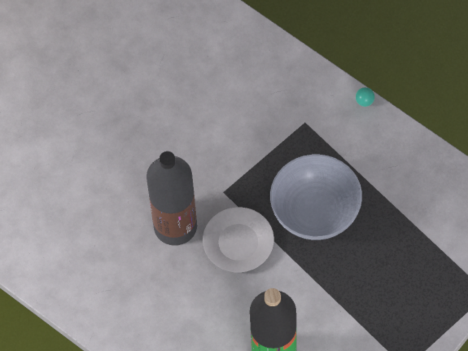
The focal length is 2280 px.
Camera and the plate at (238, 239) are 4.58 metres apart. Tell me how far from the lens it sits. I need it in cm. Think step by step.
Depth = 458.0 cm (from the question)
Answer: 458.0 cm
